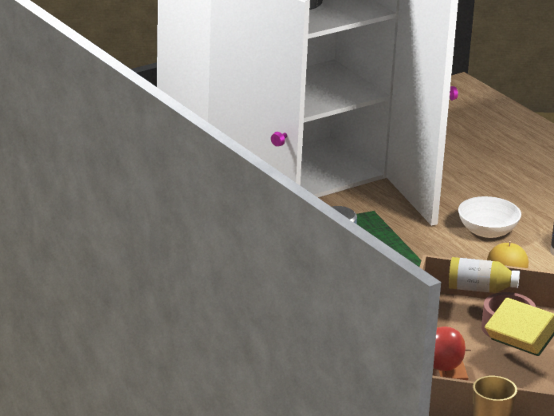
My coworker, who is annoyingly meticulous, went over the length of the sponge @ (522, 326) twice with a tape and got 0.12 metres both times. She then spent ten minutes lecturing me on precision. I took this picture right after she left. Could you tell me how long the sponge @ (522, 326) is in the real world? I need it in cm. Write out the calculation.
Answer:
Physical span = 12.0 cm, as given
Answer: 12.0 cm
